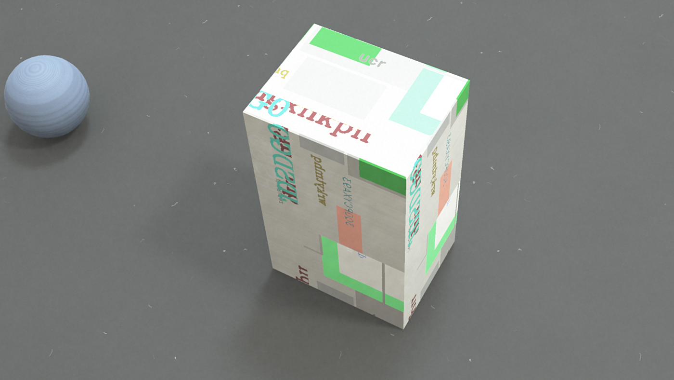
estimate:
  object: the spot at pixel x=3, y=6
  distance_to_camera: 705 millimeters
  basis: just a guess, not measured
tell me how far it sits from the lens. 751 millimeters.
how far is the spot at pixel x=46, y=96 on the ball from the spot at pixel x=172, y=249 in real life 134 millimeters.
